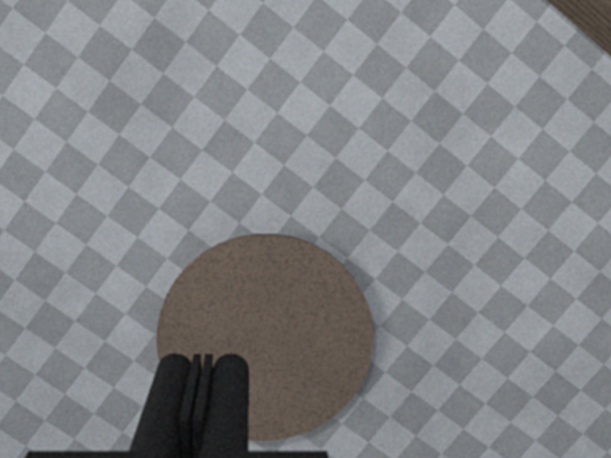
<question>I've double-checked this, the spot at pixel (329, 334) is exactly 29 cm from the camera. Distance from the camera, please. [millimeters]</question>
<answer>290</answer>
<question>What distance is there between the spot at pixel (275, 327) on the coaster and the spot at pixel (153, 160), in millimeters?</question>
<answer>87</answer>
